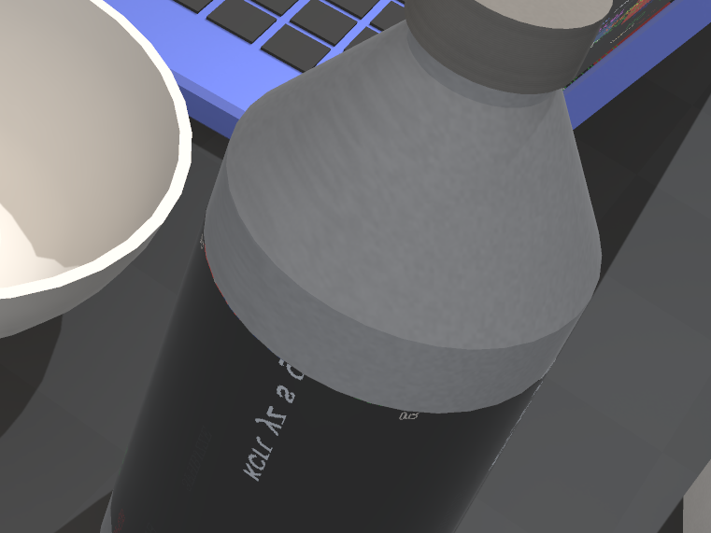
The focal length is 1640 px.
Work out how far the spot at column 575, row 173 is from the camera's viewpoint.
277 millimetres.
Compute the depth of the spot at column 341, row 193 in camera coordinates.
264 millimetres.
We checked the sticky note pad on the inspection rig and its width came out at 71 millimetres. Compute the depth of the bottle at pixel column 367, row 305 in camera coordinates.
264 millimetres.
